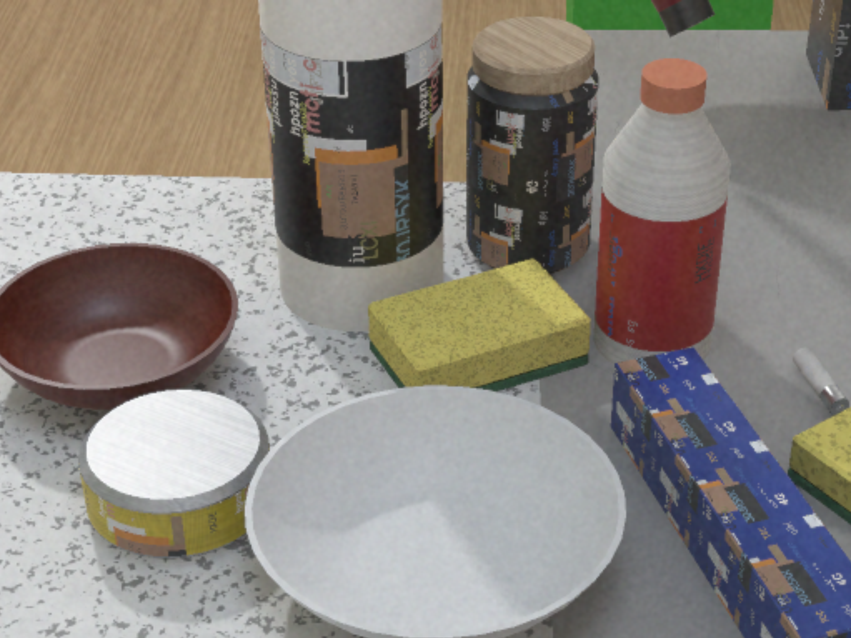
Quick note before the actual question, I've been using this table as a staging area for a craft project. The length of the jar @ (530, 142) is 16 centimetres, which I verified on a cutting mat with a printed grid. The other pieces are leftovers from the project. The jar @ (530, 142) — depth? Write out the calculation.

Real span = 16.0 cm, as given
Endpoints: (523, 261), (536, 18)
Apparent span = √((536 − 523)² + (261 − 18)²) = 243 px
Focal length ≈ 1780 px
Distance from the camera = focal length × real span ÷ apparent span = 1780 × 16.0 ÷ 243 = 117.2 cm
